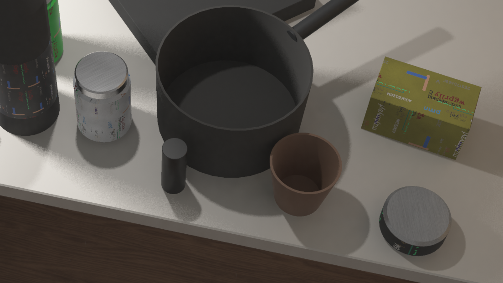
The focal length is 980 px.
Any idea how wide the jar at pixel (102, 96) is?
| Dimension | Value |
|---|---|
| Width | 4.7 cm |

4.7 cm.

